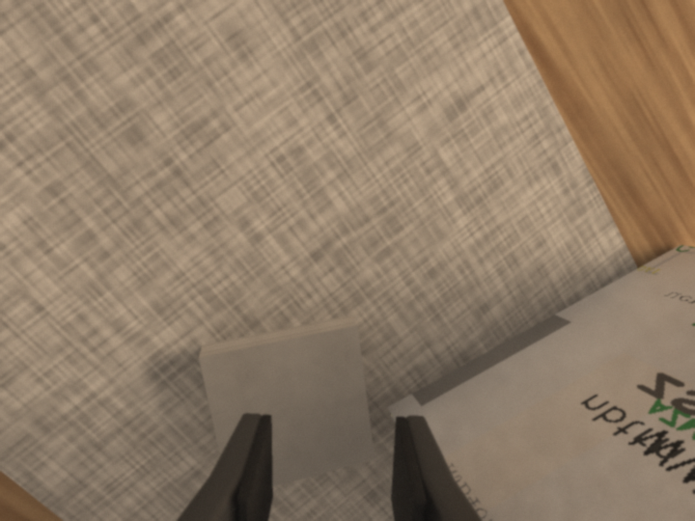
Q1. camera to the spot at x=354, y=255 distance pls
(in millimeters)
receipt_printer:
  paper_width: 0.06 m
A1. 138 mm or so.

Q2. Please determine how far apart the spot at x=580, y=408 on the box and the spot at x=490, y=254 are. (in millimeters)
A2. 55 mm

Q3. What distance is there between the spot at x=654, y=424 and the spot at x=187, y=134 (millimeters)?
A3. Estimated: 139 mm.

